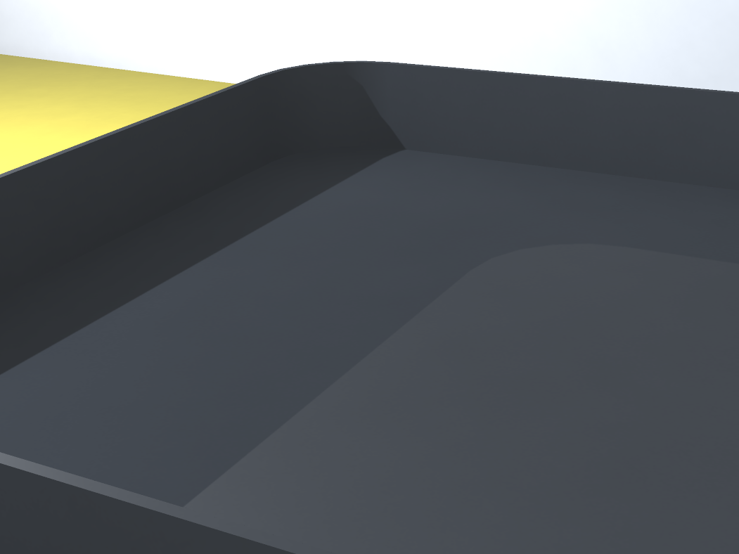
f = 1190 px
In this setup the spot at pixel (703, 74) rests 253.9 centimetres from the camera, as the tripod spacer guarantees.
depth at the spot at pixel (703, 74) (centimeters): 253.9
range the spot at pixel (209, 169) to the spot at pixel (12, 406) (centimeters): 13.9
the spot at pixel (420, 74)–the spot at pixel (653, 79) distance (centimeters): 232.4
